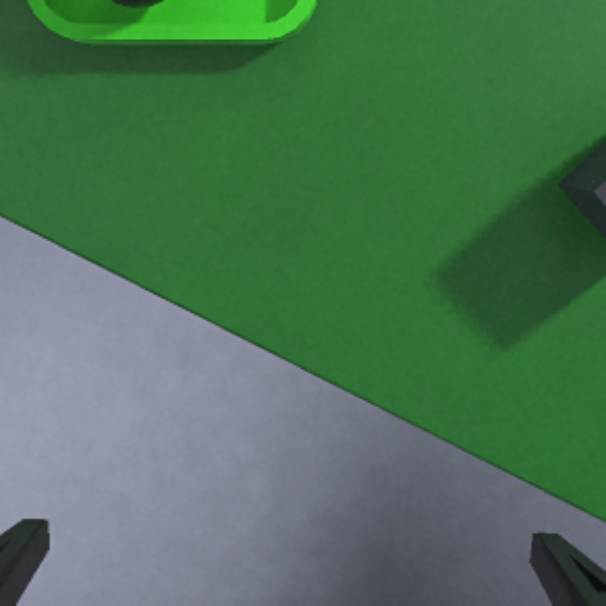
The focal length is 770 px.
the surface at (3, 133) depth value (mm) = 320
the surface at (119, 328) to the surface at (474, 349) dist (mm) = 952
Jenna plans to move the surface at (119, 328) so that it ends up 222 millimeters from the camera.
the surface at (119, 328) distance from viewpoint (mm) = 1213
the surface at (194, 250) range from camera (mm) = 327
